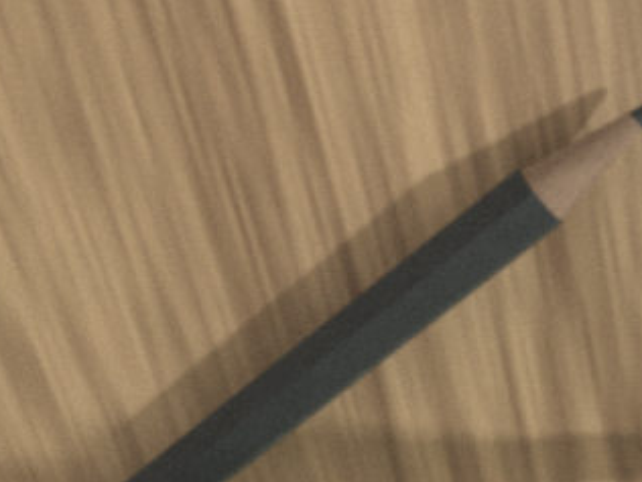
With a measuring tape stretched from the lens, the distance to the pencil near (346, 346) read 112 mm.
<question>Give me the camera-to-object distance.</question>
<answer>112 mm</answer>
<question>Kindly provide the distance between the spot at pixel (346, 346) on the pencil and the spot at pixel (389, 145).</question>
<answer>~28 mm</answer>
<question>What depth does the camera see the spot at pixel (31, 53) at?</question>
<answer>~112 mm</answer>
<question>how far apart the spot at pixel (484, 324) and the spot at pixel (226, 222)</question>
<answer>~40 mm</answer>
